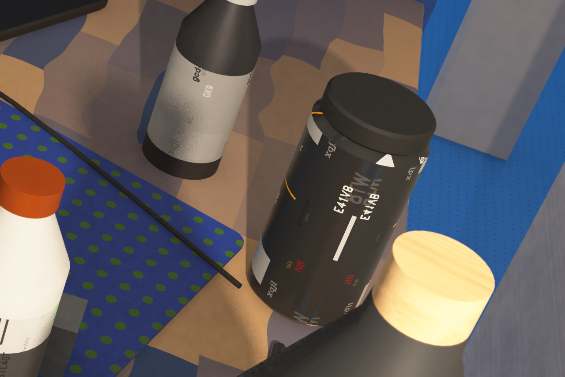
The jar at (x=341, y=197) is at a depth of 773 millimeters.
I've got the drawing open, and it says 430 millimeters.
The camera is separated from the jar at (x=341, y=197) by 430 millimeters.
